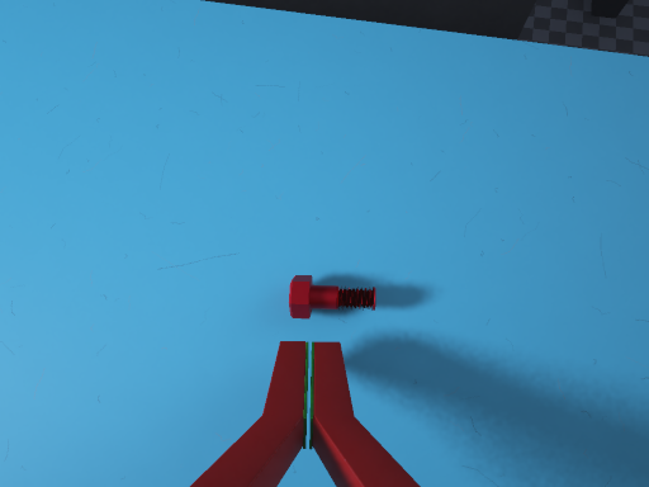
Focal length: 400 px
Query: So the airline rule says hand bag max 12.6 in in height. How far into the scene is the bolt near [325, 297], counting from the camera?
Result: 5 in
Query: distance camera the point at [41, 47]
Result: 7.1 in
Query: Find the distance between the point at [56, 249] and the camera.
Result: 5.8 in
